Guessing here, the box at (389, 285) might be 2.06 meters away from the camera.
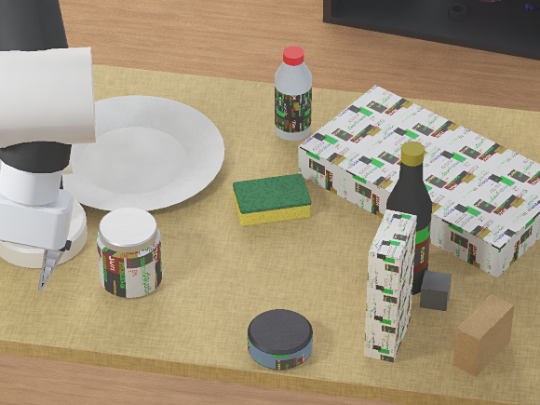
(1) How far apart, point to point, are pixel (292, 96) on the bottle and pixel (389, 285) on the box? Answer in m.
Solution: 0.47 meters
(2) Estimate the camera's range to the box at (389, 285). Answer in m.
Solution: 2.63 meters
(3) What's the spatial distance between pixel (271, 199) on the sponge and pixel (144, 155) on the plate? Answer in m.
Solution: 0.22 meters
